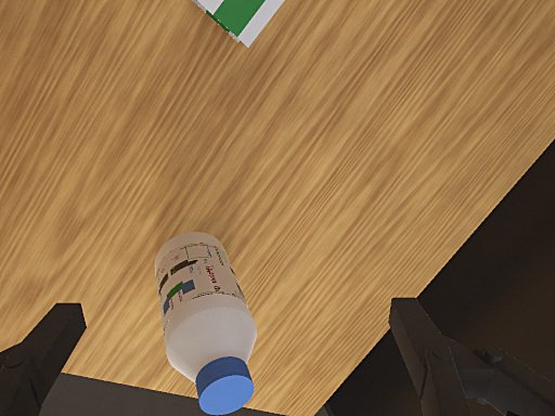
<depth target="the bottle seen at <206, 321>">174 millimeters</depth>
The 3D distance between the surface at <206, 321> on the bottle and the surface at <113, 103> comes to 107 millimeters.
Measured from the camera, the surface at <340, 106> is 226 millimeters away.
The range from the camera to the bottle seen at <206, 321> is 174 millimeters.
